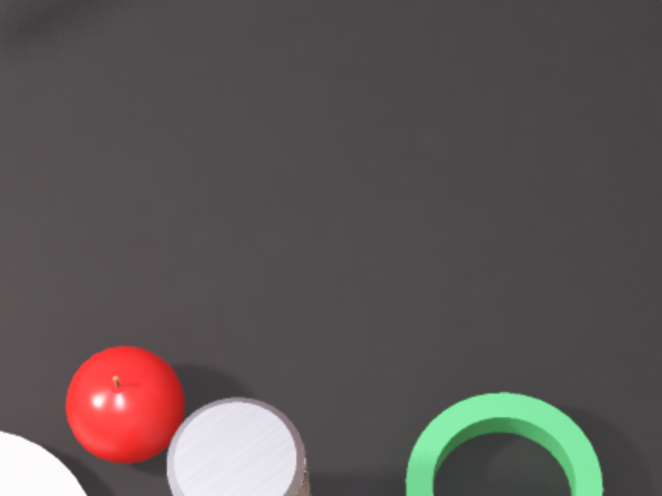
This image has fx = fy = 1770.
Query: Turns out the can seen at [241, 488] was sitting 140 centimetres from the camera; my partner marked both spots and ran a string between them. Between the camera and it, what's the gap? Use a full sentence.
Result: The camera sees the can seen at [241, 488] at a depth of 140 centimetres.
